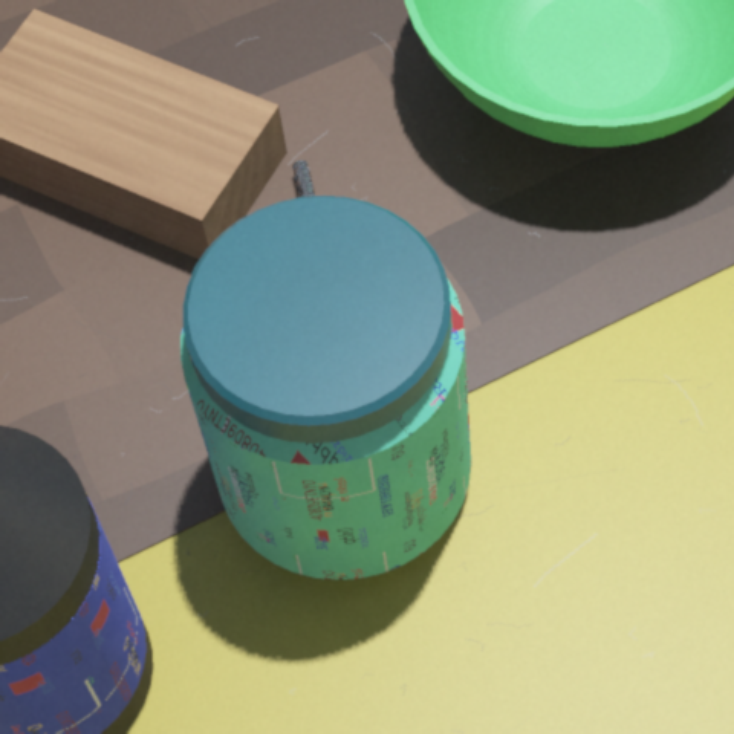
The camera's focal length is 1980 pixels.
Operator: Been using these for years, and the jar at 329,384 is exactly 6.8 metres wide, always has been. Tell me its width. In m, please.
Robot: It looks closer to 0.082 metres, so I'd double-check that 6.8 metres.
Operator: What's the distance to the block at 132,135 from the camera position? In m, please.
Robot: ~0.707 metres
